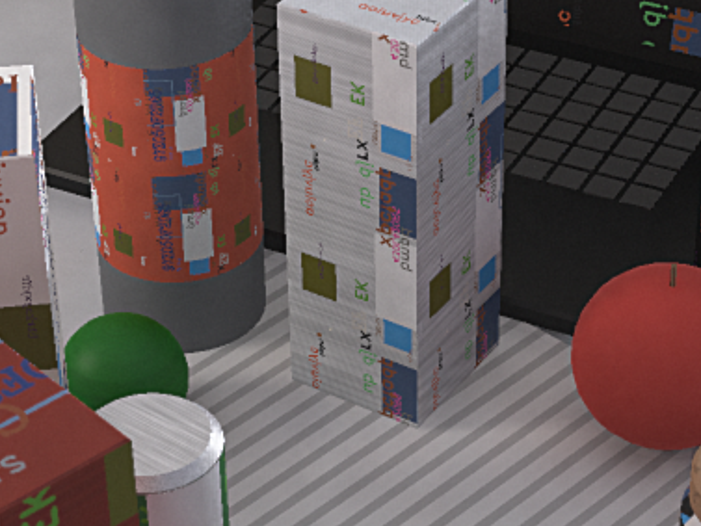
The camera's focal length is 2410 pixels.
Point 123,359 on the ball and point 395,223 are 12.7 cm apart.
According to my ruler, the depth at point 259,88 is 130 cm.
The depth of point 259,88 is 130 cm.
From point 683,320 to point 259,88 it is 35.5 cm.
